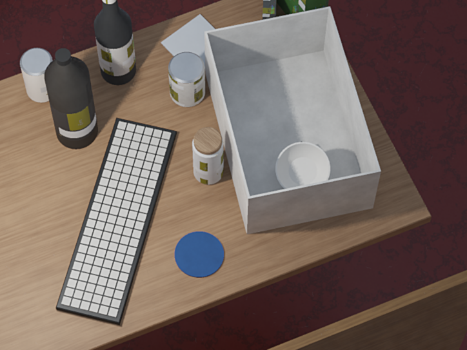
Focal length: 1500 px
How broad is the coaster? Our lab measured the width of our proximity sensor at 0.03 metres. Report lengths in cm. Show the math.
Distance ≈ 298.6 cm
Endpoints: (174, 254), (223, 254)
Span in pixels = 223 − 174 = 49 px
Real span = distance × span in pixels ÷ focal length = 298.6 × 49 ÷ 1500 = 9.8 cm
